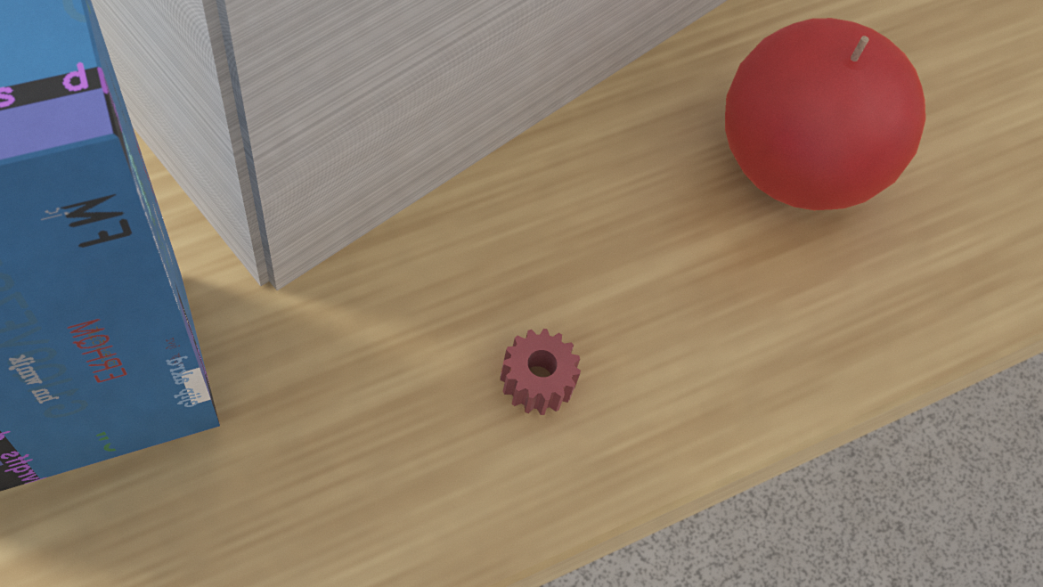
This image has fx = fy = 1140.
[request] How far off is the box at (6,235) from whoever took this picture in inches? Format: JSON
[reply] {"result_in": 9.6}
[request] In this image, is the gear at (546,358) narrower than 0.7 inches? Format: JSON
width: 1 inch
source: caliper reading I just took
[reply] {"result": false}
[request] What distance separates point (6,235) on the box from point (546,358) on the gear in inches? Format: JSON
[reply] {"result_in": 7.7}
